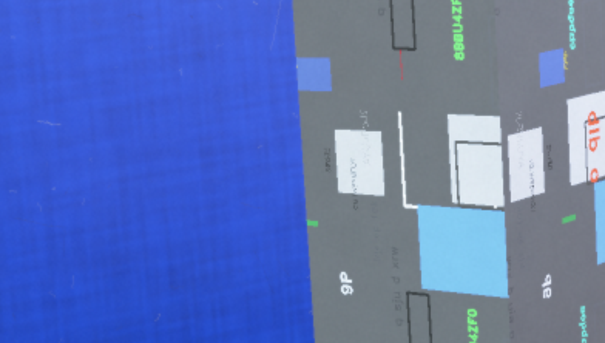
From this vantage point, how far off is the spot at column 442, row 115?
The depth is 48.7 centimeters.
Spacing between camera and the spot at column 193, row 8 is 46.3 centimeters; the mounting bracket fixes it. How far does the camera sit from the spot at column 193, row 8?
46.3 centimeters.
